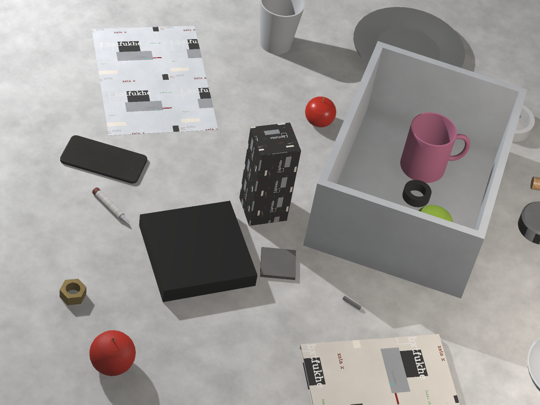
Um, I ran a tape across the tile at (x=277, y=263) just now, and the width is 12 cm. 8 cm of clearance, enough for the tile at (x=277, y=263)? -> No
